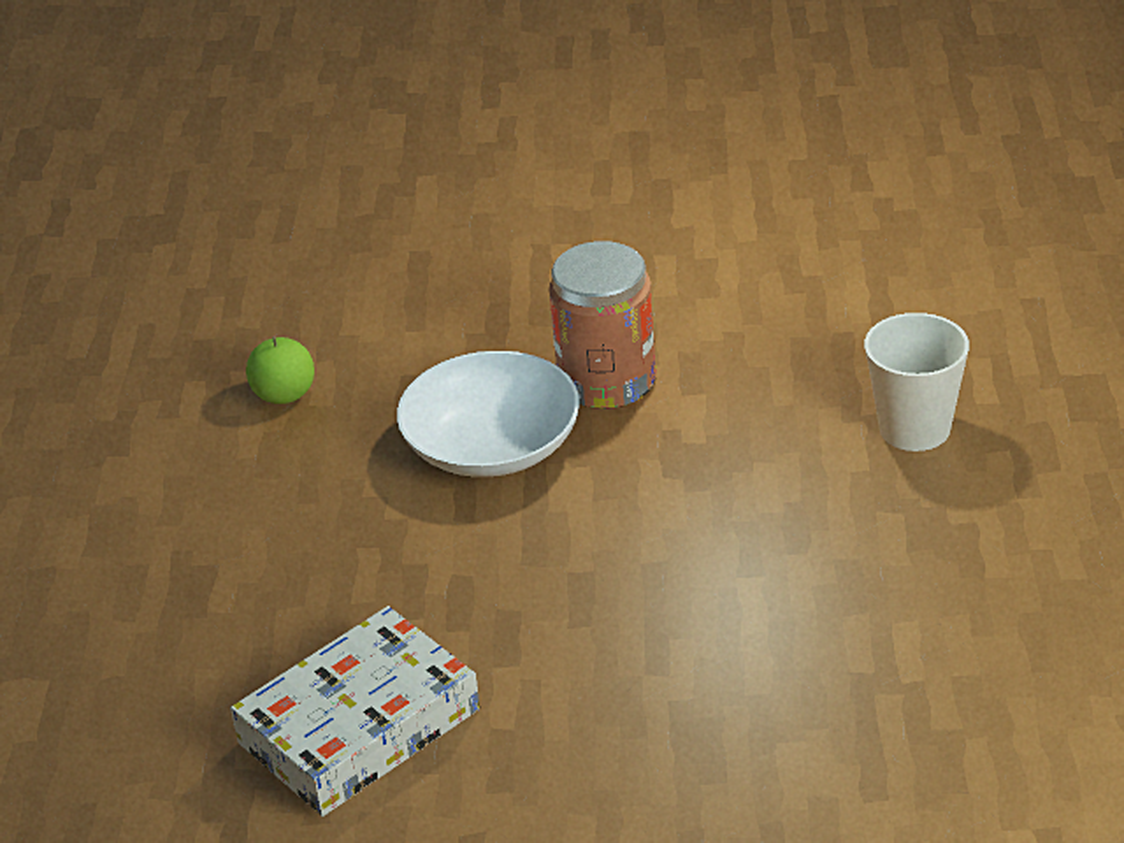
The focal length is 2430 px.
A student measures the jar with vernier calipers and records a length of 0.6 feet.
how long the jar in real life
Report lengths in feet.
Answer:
0.6 feet
